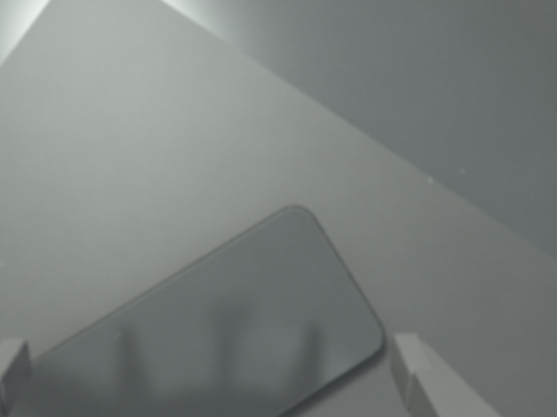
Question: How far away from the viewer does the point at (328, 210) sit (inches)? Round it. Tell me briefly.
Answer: Looks like 10 in.

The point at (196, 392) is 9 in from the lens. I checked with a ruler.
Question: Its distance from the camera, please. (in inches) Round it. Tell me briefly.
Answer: Depth: 9 in.

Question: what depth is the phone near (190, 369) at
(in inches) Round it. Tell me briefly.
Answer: The depth is 9 in.

